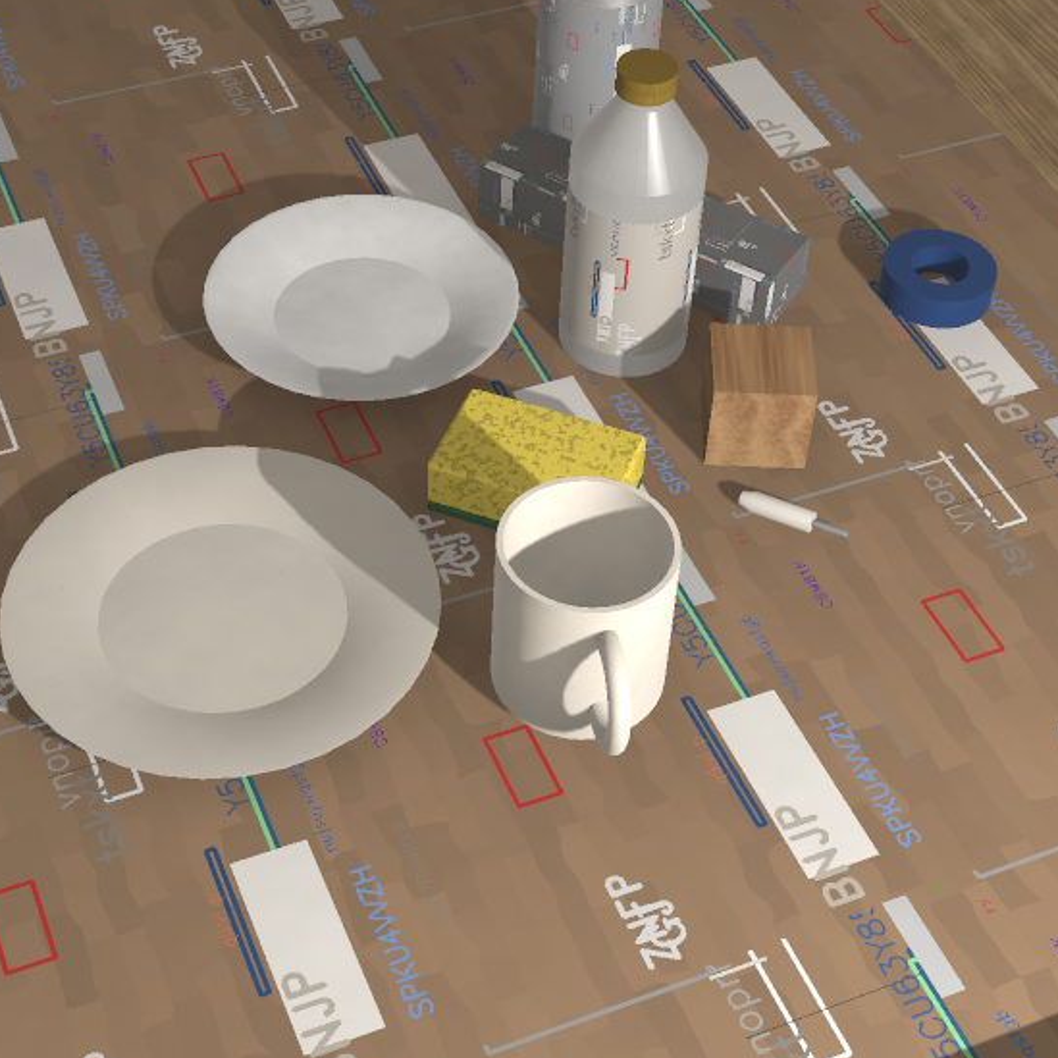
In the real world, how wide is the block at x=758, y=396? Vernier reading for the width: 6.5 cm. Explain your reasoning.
Actual size: about 6.5 cm (given)
There's nothing to calculate: the width is 6.5 cm.
